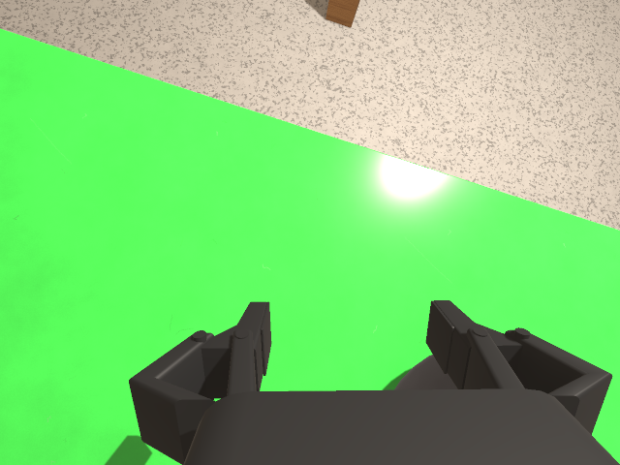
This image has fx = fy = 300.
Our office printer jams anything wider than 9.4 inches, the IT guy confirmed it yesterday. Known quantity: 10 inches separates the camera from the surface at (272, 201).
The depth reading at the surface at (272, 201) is 10 inches.
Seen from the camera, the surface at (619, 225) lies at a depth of 43 inches.
